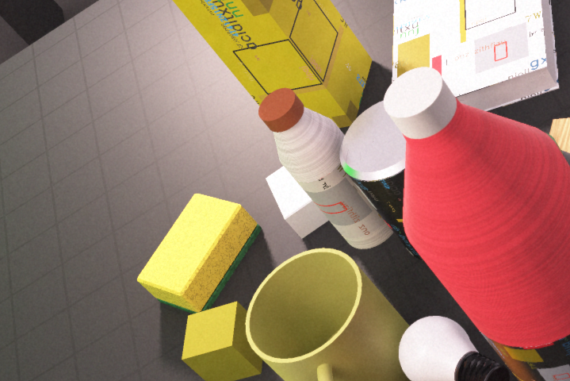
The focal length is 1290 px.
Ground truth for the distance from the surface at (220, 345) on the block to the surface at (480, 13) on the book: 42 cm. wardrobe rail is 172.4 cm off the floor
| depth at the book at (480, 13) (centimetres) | 128.3 |
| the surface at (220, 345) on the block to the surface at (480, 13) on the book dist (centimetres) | 42 |
